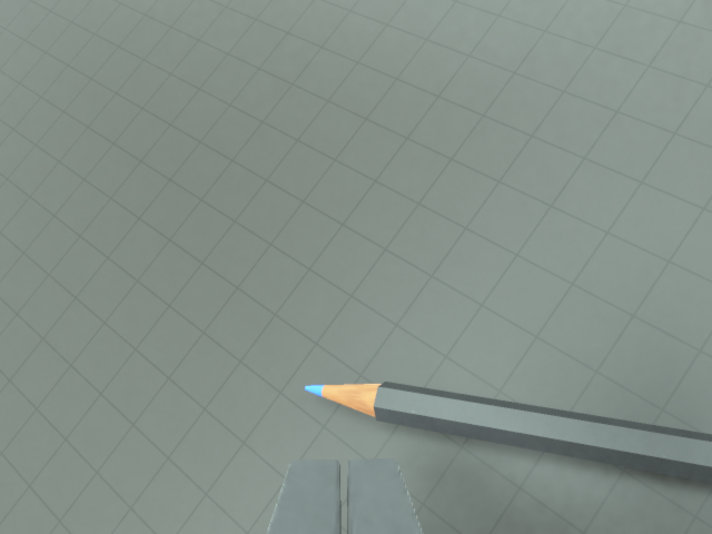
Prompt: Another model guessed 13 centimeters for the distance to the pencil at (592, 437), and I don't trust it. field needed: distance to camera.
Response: roughly 15.8 centimeters

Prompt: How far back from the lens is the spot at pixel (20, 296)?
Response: roughly 24.4 centimeters

